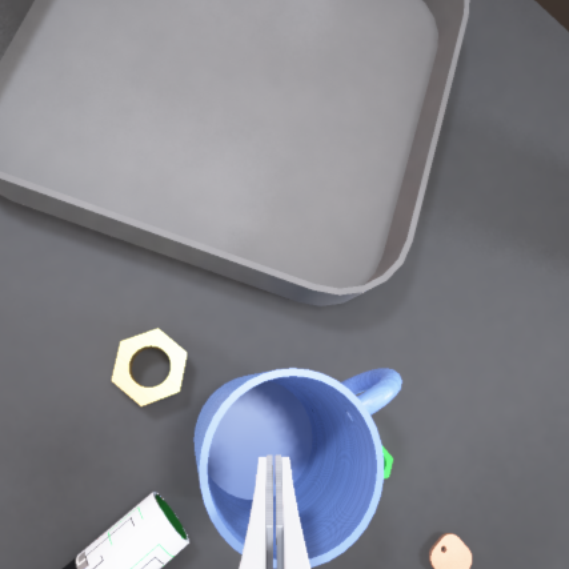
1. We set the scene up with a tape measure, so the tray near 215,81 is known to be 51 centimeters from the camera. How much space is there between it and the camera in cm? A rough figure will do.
51
